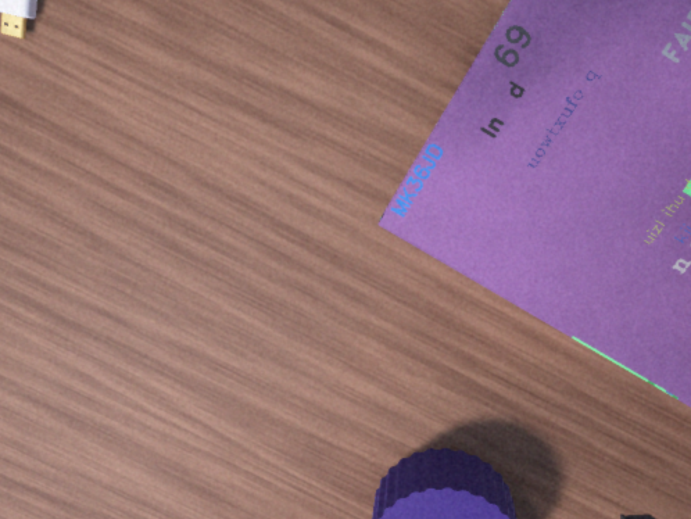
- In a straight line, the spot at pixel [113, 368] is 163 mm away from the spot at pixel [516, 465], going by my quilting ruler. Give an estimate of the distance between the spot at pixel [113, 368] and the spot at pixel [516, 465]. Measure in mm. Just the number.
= 163
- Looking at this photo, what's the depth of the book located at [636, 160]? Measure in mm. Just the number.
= 201
